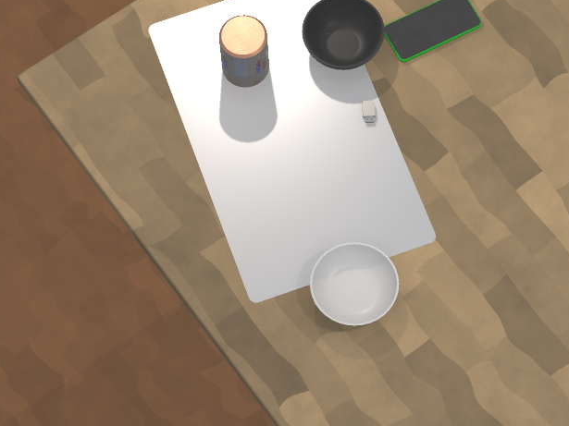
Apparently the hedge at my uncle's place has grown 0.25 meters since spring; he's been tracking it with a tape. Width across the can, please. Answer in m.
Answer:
0.07 meters
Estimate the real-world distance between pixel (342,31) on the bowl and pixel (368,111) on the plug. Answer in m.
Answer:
0.15 meters
